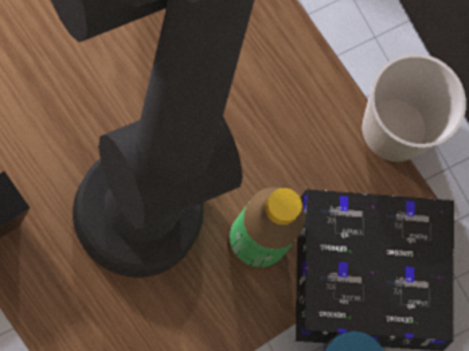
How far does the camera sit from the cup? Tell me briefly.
3.87 meters from the camera.

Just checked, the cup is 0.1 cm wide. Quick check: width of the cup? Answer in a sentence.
About 0.1 meters, going by the photo. Is 0.1 cm a typo?

